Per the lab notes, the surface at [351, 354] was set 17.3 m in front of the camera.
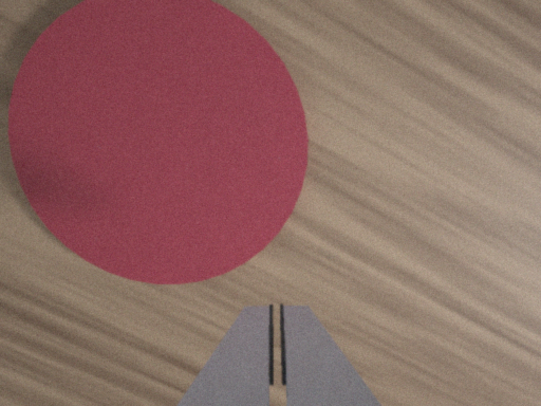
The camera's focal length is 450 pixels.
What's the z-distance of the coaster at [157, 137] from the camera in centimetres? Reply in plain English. 14.4 centimeters.
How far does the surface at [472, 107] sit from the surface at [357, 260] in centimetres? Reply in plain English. My estimate is 6.4 centimeters.
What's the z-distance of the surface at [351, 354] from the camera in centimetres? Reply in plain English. I think there's been a mix-up: it looks like 17.3 centimeters, not 17.3 m.
